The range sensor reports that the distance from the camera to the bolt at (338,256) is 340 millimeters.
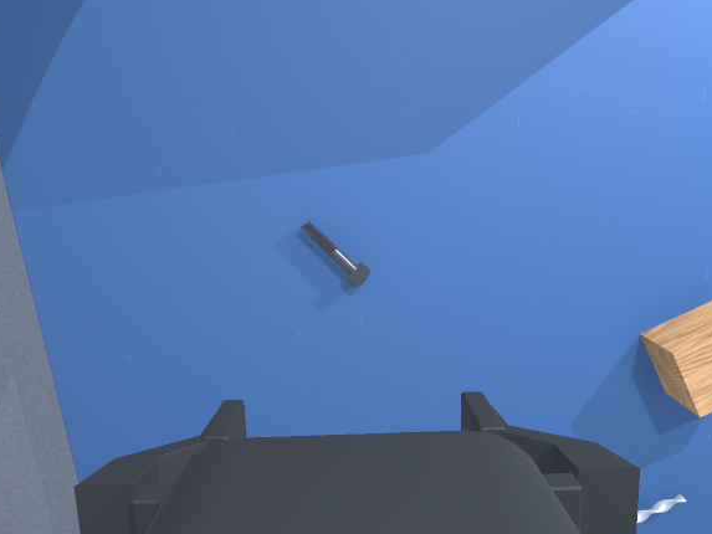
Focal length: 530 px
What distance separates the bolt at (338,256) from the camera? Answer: 340 millimeters
